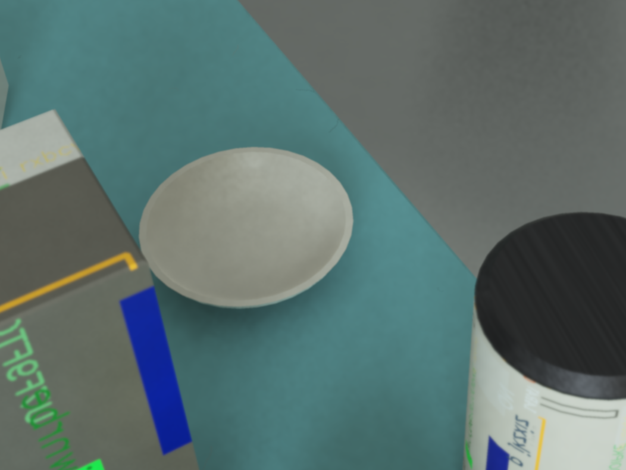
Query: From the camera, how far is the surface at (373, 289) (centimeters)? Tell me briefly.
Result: The camera is separated from the surface at (373, 289) by 49.6 centimetres.
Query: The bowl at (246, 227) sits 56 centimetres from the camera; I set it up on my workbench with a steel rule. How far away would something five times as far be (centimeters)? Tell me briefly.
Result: That comes to 280 centimetres.
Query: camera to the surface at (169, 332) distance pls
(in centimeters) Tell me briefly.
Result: Along the camera's viewing axis, the surface at (169, 332) is 52.7 centimetres out.
